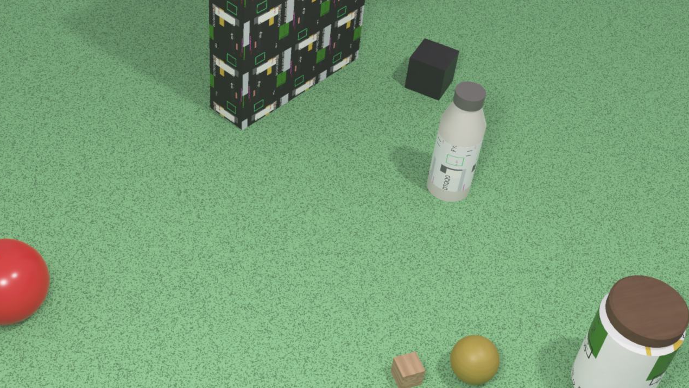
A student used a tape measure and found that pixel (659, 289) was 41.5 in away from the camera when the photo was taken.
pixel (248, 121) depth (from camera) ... 55.6 in
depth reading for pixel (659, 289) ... 41.5 in
